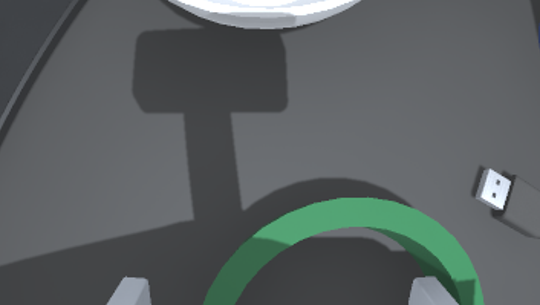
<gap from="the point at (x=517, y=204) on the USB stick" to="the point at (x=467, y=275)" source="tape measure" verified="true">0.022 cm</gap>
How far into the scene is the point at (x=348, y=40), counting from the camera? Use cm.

13.8 cm

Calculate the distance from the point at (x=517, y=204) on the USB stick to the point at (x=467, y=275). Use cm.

Roughly 4.2 cm. The 0.022 cm figure must have the wrong number or unit.

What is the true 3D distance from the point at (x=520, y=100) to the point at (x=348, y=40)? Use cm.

8.4 cm

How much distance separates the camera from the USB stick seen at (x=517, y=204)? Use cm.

11.8 cm

